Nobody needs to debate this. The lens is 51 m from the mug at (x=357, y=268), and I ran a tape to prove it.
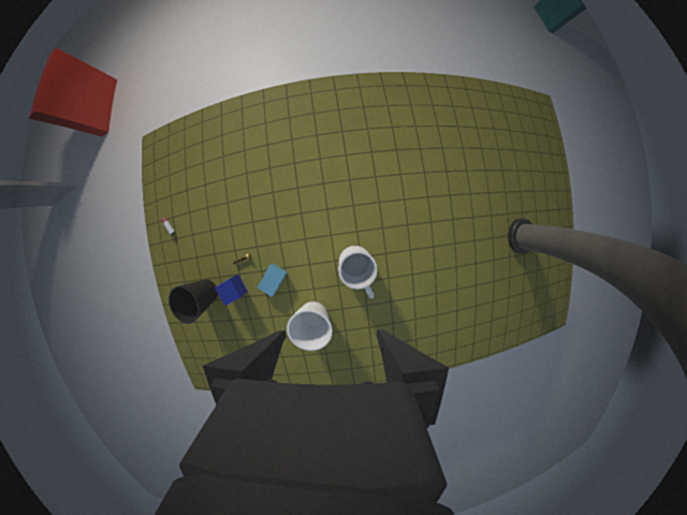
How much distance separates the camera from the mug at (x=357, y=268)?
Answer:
That 51 m doesn't fit this picture. I'd estimate 51 centimeters.
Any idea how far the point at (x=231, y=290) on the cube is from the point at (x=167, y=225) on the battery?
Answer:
24.1 centimeters
